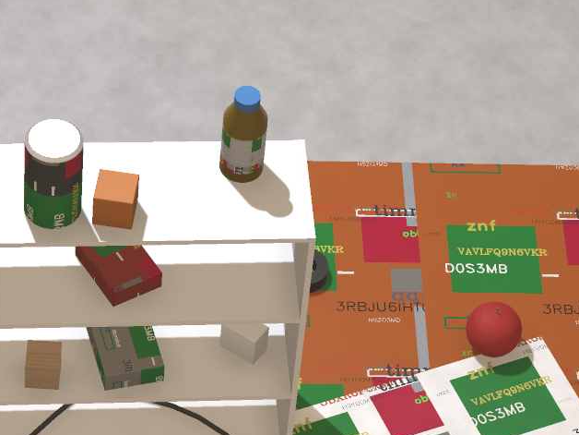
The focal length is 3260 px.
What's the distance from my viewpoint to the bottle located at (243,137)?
3.73 metres

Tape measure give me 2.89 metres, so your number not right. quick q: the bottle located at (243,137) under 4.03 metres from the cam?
Yes

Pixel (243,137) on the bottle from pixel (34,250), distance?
0.25 metres

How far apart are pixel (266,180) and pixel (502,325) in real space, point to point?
0.4 metres

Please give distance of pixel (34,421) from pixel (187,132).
1.1 metres

